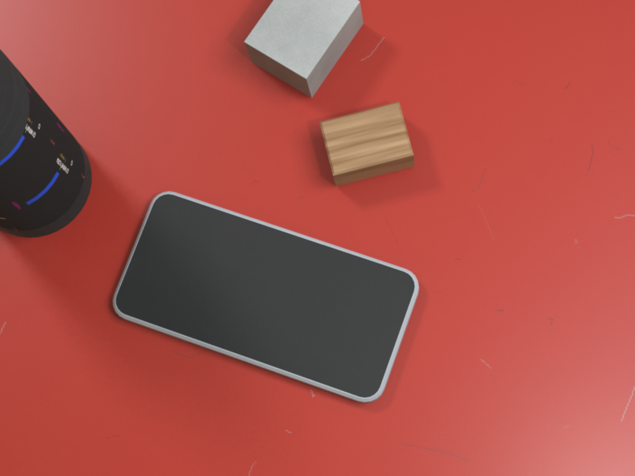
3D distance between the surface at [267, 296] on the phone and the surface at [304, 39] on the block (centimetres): 14
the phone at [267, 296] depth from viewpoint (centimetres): 70
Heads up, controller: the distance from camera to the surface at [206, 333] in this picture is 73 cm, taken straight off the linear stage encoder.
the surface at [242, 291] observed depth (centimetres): 73
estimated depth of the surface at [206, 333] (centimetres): 73
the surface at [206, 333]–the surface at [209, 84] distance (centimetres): 15
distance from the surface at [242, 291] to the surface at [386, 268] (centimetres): 8
